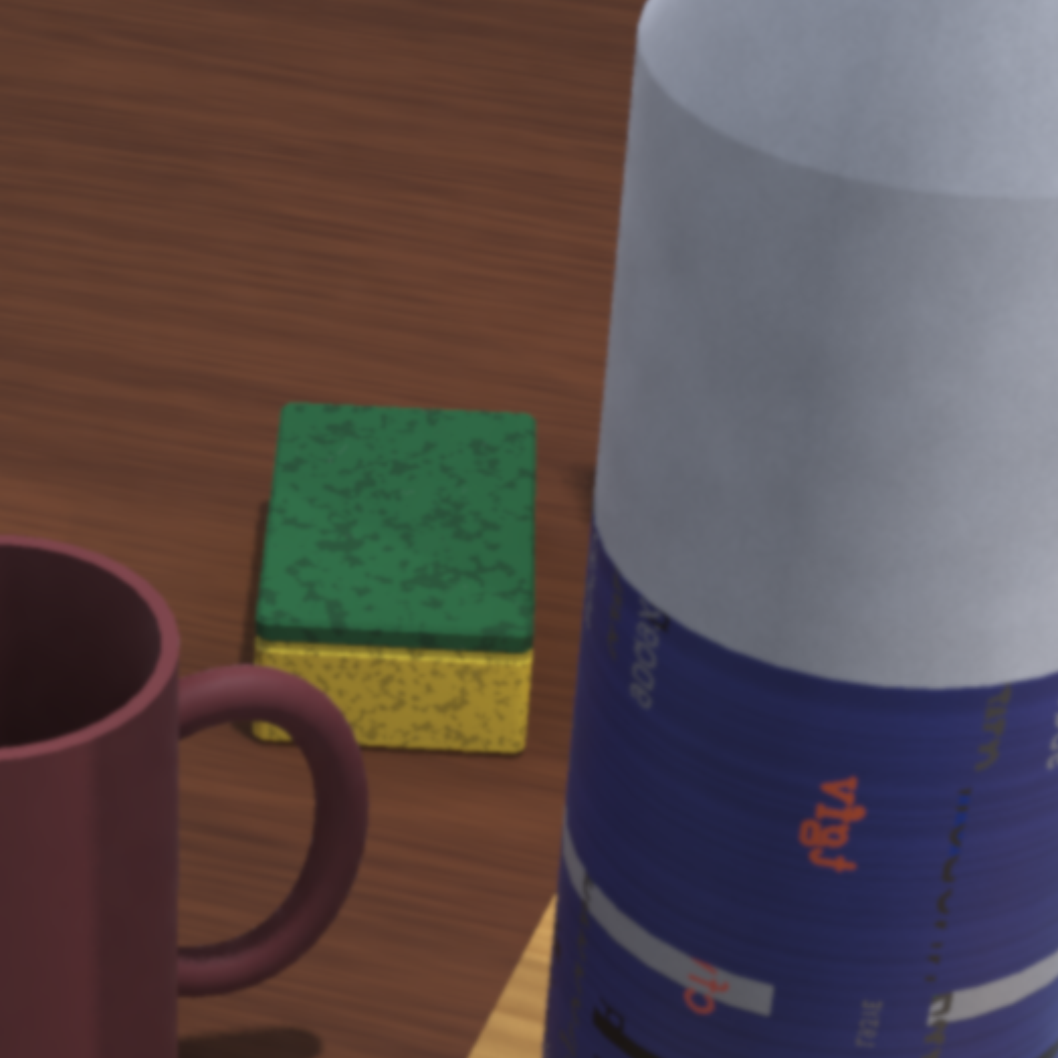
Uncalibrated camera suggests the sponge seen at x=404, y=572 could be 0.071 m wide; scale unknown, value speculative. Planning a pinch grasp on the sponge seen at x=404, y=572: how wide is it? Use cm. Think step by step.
Distance from the camera: about 73.0 cm
Opposite edges: (260, 571), (534, 584)
Span in pixels = sqrt((534 - 260)^2 + (584 - 571)^2) = 274 px
Focal length: about 3420 px
Physical span = distance from the camera * span in pixels / focal length = 73.0 * 274 / 3420 = 5.8 cm
